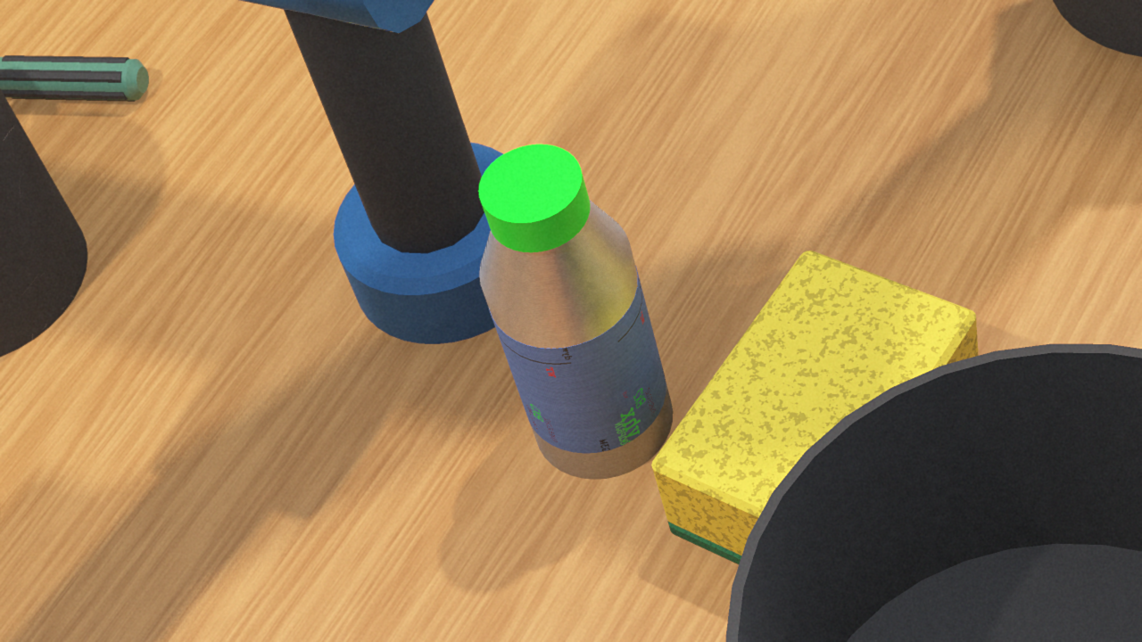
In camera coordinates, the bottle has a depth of 23.6 inches.
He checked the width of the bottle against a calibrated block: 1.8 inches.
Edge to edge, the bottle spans 1.8 inches.
